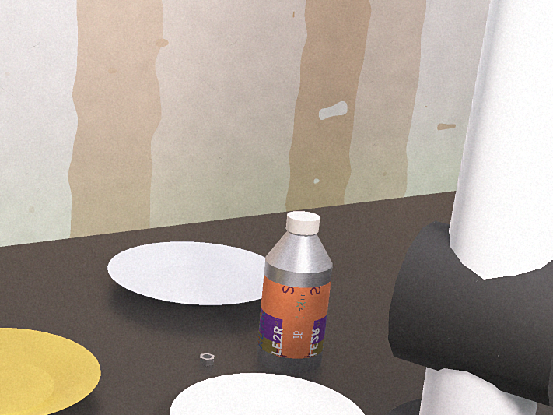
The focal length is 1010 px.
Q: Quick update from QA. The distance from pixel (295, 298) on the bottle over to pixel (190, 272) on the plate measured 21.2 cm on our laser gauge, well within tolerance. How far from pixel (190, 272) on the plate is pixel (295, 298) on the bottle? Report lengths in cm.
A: 21.2
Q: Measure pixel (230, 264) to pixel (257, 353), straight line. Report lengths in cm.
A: 19
